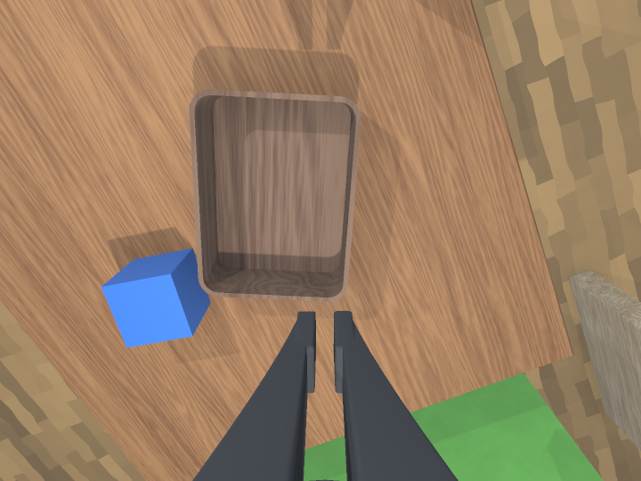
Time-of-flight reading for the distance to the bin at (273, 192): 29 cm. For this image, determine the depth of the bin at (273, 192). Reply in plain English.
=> The range from the camera to the bin at (273, 192) is 29 cm.
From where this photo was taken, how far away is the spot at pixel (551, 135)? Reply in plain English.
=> The spot at pixel (551, 135) has a depth from the camera of 97 cm.
